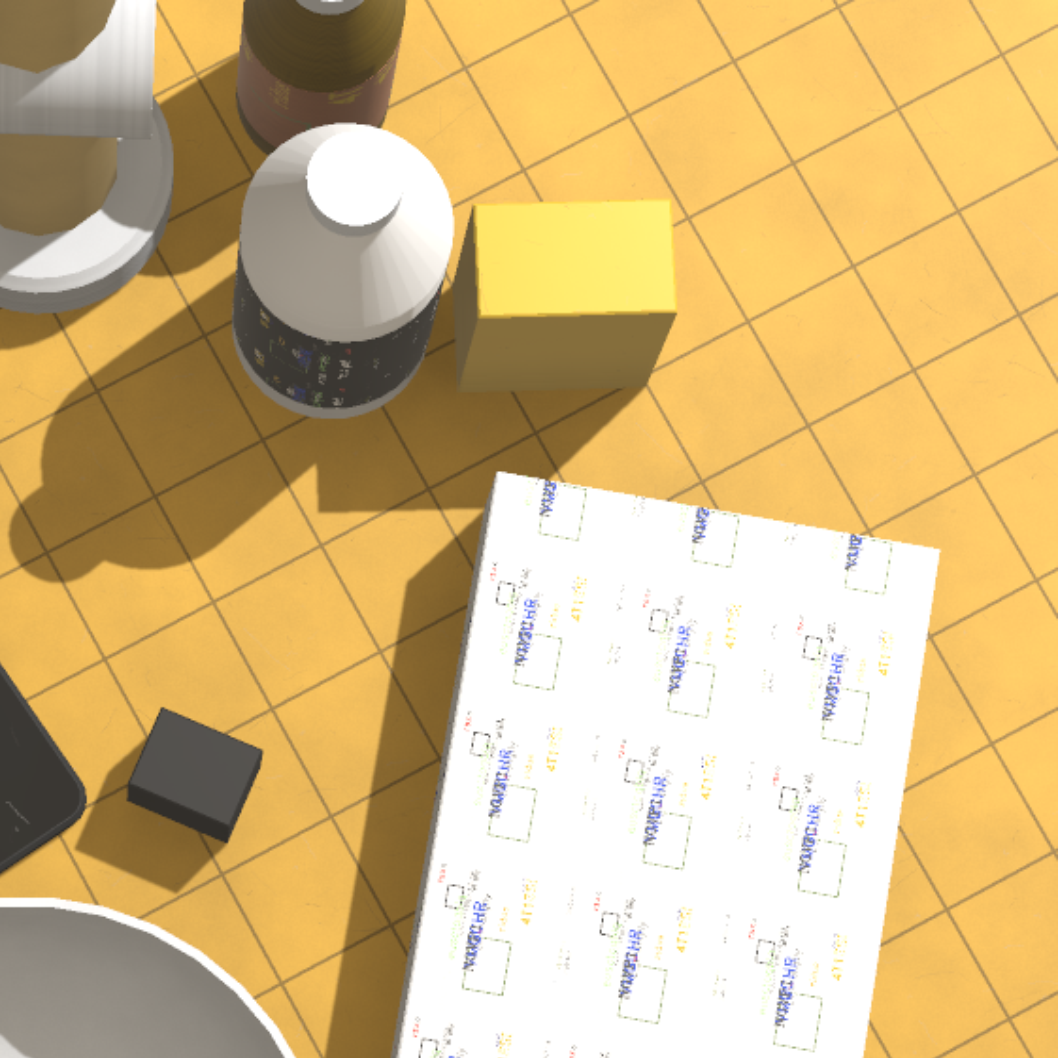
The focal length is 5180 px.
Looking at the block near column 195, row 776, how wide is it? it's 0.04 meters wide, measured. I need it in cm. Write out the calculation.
Actual span = 4.0 cm (as stated)
Answer: 4.0 cm
